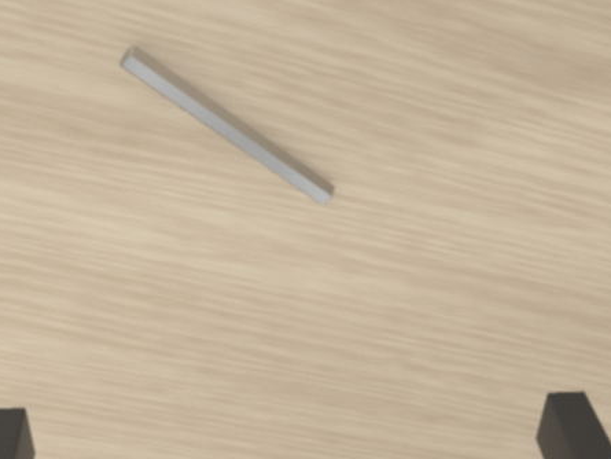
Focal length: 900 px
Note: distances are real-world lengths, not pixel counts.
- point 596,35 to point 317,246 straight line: 0.085 metres.
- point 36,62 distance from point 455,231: 0.116 metres.
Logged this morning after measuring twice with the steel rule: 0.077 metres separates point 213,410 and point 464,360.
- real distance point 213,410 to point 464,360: 0.077 metres.
